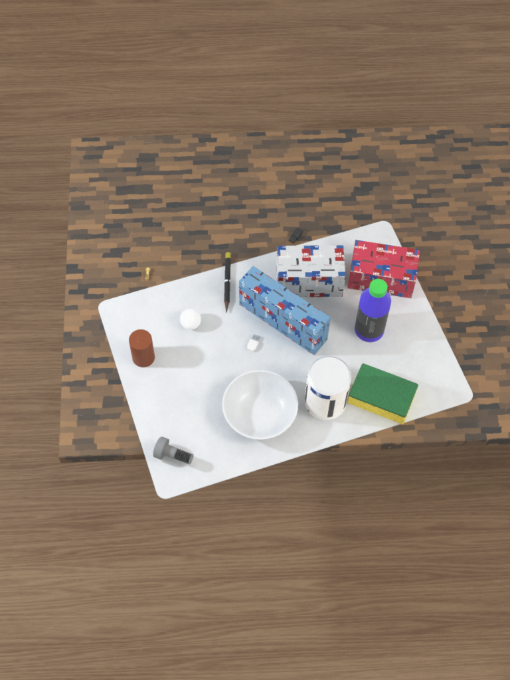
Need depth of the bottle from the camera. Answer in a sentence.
Its depth is about 1.87 meters.

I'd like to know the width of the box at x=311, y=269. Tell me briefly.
roughly 0.12 meters

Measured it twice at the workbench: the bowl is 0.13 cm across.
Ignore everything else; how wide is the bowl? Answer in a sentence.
About 0.13 meters, going by the photo. Is 0.13 cm a typo?

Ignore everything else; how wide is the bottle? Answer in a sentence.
That'd be about 0.05 meters.

